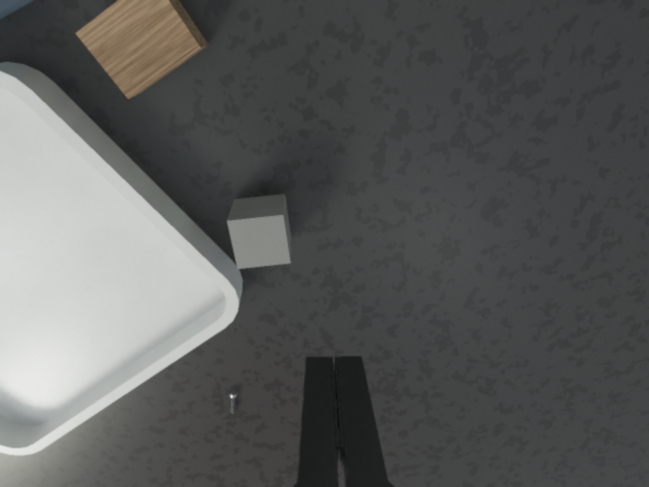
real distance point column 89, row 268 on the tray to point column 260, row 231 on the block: 0.119 meters
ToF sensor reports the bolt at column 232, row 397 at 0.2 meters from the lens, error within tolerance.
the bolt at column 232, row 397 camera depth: 0.2 meters
